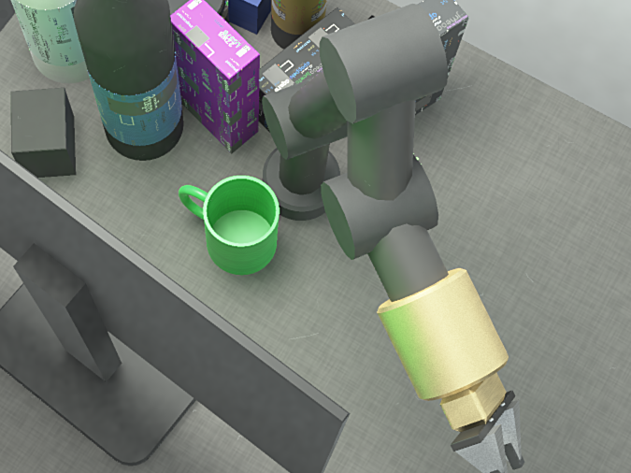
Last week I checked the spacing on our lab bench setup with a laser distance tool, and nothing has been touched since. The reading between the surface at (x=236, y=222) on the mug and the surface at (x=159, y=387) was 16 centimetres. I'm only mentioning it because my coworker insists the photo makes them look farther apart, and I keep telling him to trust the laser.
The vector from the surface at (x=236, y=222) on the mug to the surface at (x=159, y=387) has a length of 16 centimetres.
